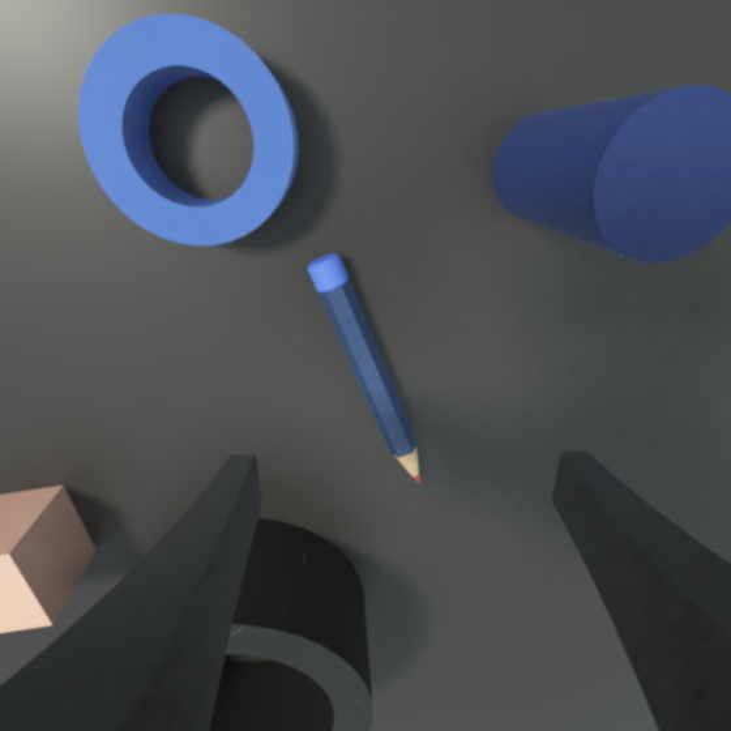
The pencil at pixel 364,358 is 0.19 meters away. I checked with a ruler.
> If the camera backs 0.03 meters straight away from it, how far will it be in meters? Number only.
0.22
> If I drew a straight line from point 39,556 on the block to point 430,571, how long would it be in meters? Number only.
0.185
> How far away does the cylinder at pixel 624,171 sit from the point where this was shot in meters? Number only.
0.106
